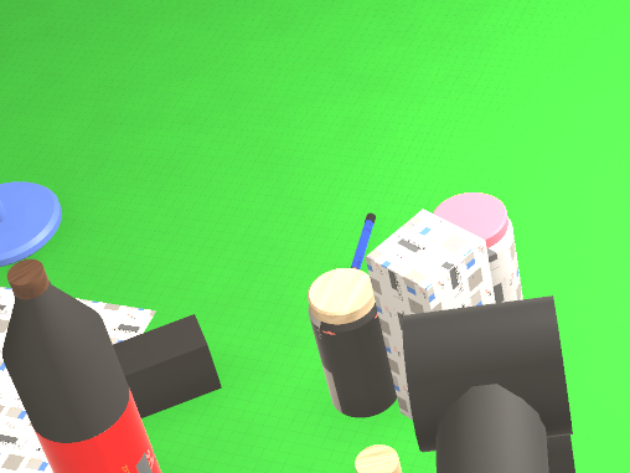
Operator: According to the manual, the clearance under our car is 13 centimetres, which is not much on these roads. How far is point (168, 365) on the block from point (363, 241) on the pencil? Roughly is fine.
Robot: The vector from point (168, 365) on the block to point (363, 241) on the pencil has a length of 27 centimetres.
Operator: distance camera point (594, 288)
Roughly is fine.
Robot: Measured from the camera, point (594, 288) is 161 centimetres away.
